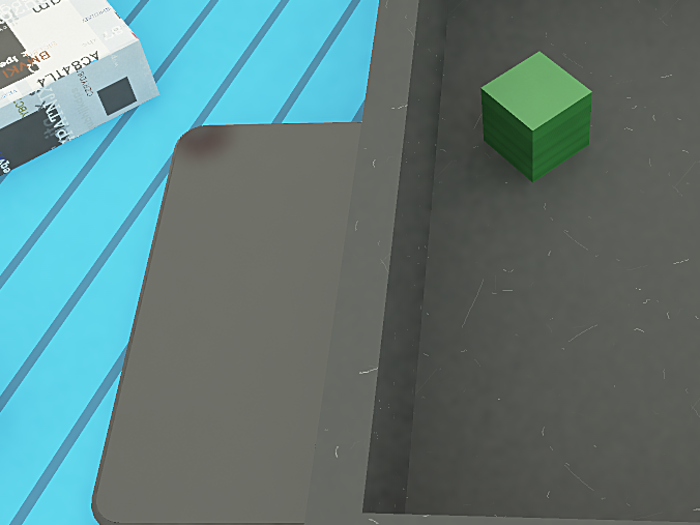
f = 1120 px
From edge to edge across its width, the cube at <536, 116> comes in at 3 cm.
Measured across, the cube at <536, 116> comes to 3 cm.
